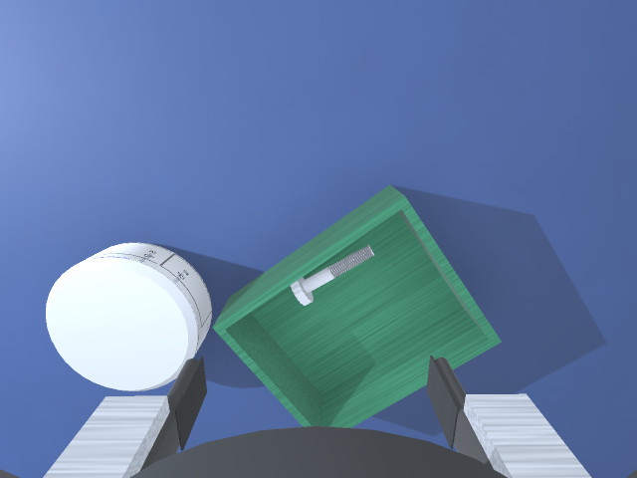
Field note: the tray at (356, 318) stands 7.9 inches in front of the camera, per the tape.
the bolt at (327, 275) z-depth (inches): 7.1
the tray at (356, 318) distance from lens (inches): 7.9
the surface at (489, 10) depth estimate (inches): 6.3
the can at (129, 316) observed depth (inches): 6.7
